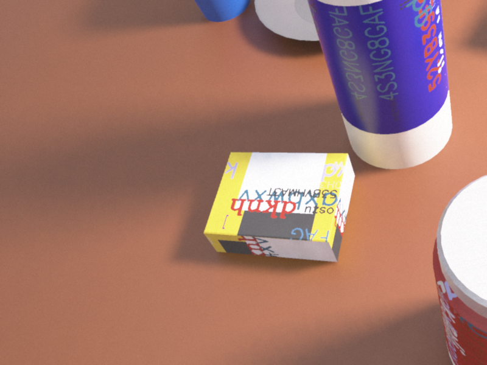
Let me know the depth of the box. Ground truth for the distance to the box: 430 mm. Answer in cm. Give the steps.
Depth = 43.0 cm, as given
Answer: 43.0 cm
